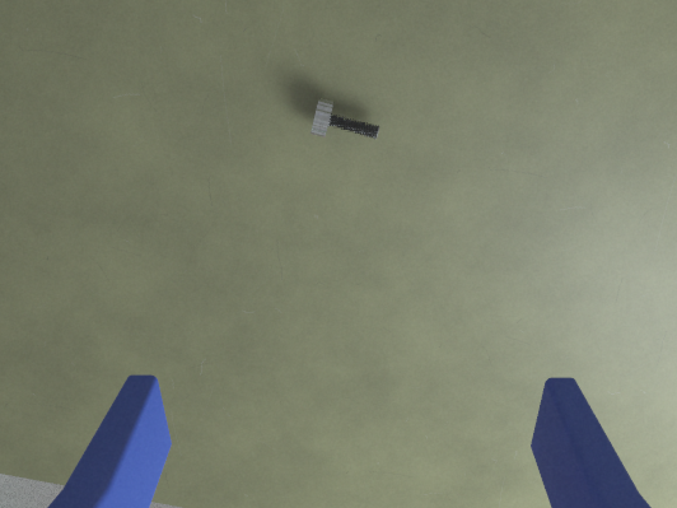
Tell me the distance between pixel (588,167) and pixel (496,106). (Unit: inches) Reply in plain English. ~2.6 in
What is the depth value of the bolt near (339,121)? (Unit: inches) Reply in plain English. The bolt near (339,121) sits about 11.8 in away.
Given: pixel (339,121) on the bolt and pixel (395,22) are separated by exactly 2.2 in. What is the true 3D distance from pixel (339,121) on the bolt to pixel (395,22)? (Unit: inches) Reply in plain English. 2.2 in, as you mentioned.
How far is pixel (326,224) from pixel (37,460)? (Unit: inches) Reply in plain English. It comes to 12.1 in.
